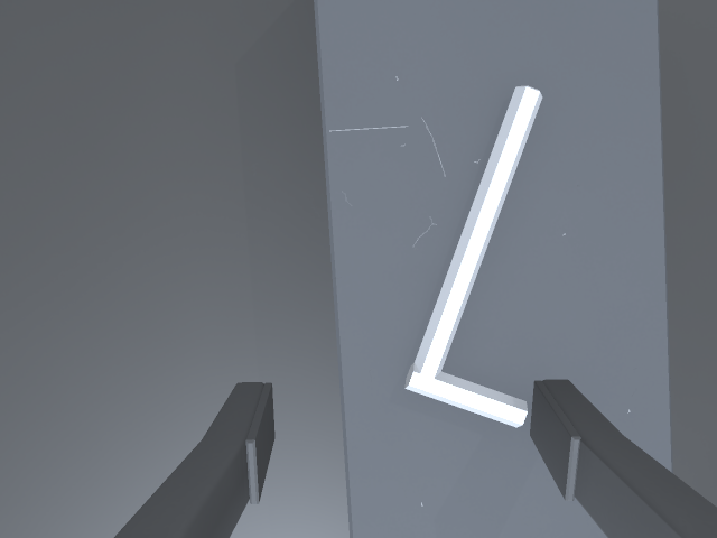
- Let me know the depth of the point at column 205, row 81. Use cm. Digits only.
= 15.4
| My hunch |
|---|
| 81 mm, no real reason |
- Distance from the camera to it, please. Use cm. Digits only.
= 15.4
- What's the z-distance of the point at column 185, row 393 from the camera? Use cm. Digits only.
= 15.9
